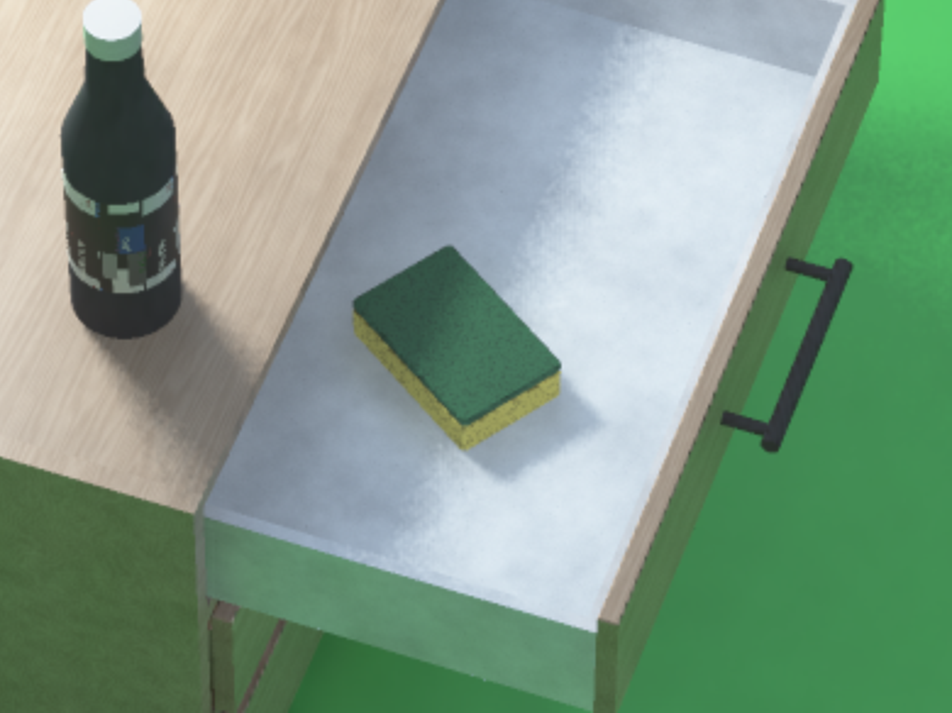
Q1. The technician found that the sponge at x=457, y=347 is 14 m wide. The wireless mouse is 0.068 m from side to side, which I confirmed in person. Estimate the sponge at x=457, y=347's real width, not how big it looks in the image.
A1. About 0.07 m, going by the photo. Is 14 m a typo?

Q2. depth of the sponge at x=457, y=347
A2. 3.6 m

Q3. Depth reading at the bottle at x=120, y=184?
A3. 3.41 m

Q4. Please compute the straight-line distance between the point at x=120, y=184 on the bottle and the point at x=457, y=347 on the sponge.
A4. 0.27 m

